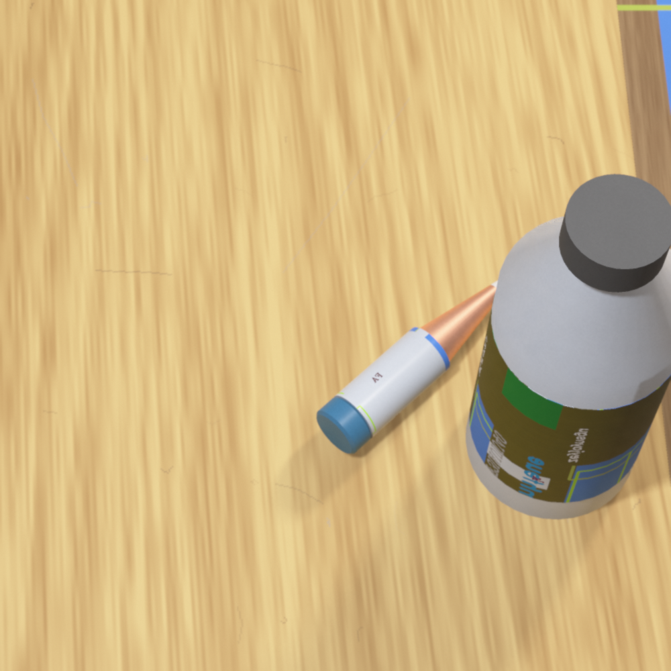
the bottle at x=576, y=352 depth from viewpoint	53 cm
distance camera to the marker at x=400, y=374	62 cm
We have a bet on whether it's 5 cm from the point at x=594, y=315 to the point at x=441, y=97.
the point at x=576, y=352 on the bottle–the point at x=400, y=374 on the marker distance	11 cm
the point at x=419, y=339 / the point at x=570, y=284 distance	12 cm
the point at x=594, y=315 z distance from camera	52 cm
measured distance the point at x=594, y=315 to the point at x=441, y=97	20 cm
